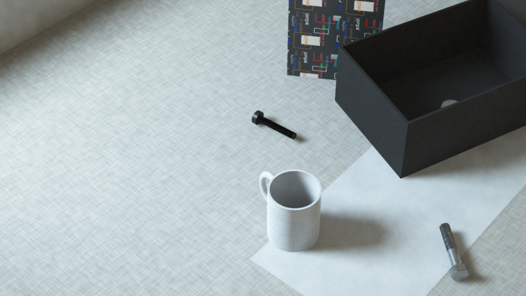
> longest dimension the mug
about 0.4 ft
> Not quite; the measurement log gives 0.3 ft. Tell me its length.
0.3 ft
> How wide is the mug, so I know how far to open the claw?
about 0.2 ft
